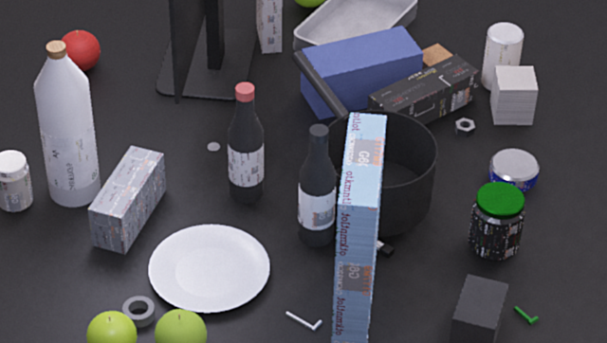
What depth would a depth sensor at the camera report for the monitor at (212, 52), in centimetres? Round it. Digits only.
254
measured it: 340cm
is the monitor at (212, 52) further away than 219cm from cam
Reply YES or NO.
YES
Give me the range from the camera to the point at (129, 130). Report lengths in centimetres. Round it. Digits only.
327
